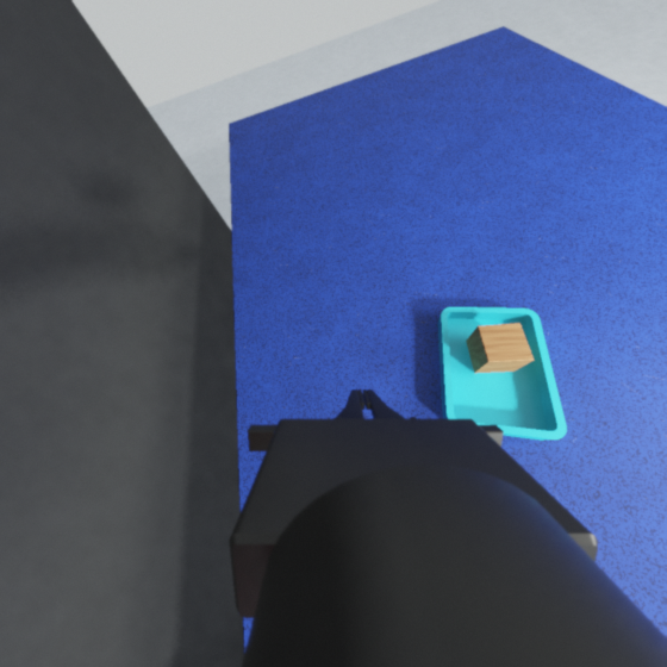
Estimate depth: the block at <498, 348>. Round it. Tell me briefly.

About 25 centimetres.

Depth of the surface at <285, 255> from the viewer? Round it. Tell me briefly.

That's 42 centimetres.

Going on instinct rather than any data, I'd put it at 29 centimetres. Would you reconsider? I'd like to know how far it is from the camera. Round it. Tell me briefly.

Approximately 42 centimetres.

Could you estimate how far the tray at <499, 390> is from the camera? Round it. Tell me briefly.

About 27 centimetres from the camera.

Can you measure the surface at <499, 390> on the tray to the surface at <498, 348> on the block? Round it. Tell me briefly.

The distance is about 6 centimetres.

